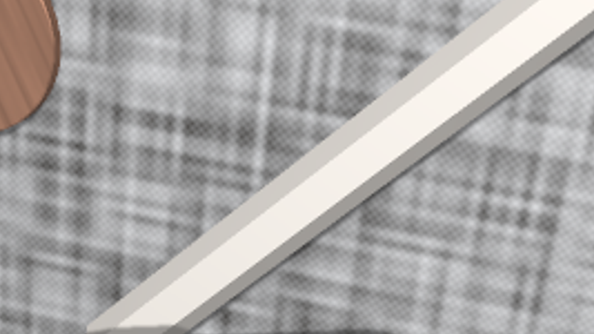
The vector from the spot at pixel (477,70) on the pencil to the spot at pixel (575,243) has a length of 25 mm.
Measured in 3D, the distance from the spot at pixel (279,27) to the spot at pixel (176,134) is 19 mm.
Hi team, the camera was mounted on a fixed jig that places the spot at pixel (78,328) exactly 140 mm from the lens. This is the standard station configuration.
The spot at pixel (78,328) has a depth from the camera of 140 mm.
